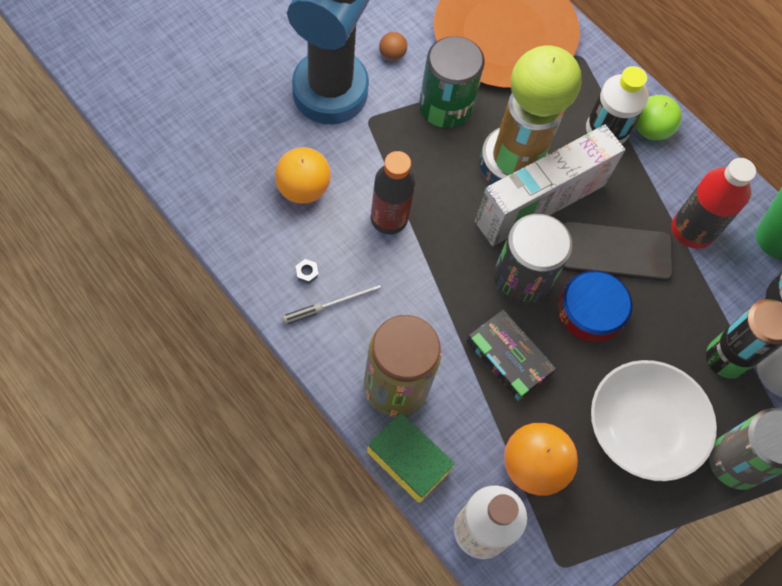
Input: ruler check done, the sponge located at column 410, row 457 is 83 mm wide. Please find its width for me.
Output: 83 mm
